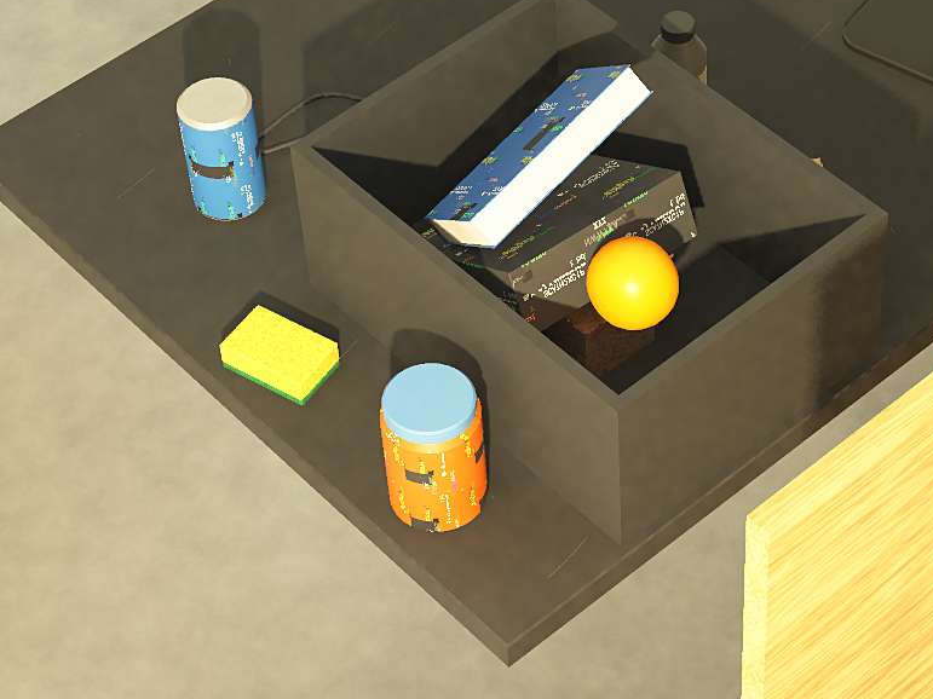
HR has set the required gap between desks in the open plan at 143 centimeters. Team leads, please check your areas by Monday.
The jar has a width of 8 centimeters.
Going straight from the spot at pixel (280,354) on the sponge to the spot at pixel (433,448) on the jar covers 24 centimeters.
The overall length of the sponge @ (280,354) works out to 9 centimeters.
